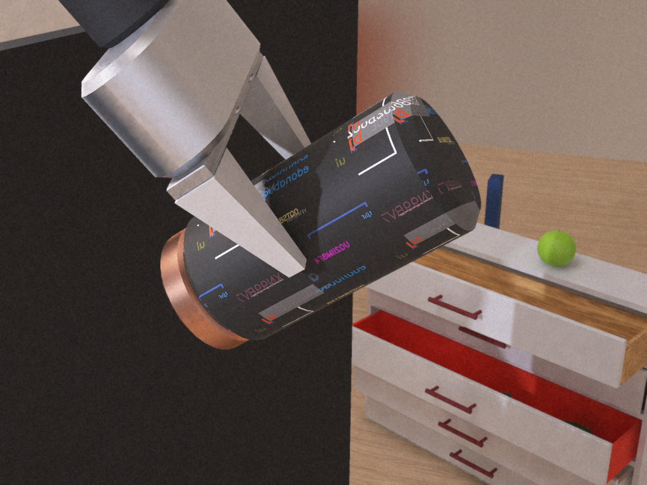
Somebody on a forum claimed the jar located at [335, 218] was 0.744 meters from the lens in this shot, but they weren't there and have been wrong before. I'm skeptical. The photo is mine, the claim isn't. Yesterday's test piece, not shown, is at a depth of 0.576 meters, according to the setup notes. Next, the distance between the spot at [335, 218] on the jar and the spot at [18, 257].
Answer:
0.242 meters
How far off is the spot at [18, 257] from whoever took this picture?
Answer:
0.51 meters
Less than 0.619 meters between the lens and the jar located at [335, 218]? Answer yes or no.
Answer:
Yes
